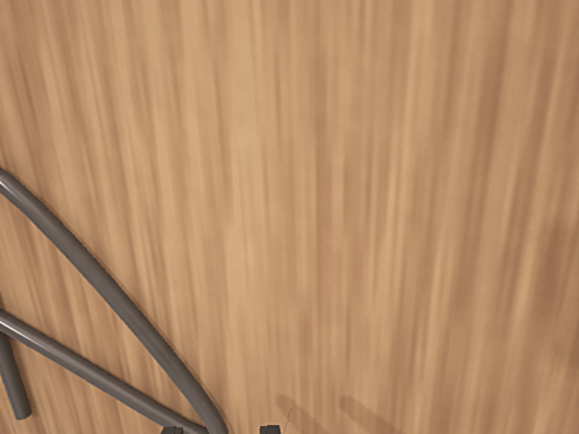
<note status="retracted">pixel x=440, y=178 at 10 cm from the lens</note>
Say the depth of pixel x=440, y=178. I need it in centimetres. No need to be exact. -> 12 cm
